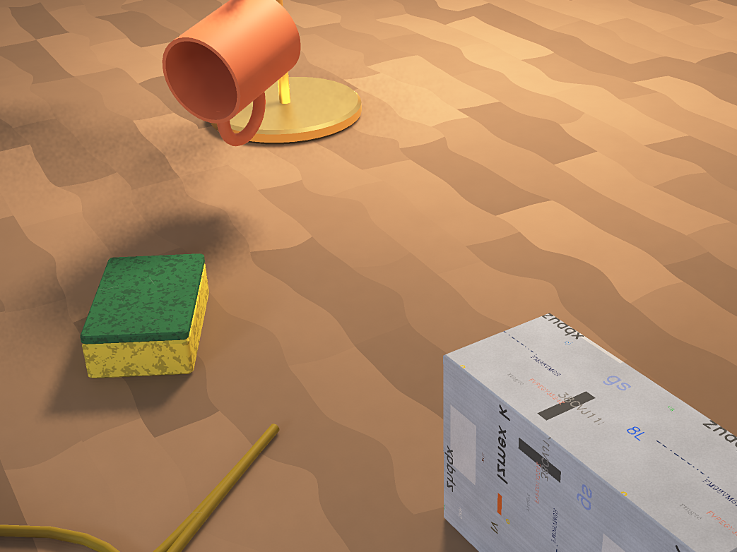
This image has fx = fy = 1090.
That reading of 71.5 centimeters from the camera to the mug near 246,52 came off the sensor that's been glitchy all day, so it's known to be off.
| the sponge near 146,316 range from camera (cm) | 68.3 |
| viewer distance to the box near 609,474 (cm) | 43.2 |
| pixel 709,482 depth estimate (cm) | 42.6 |
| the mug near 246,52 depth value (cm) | 79.2 |
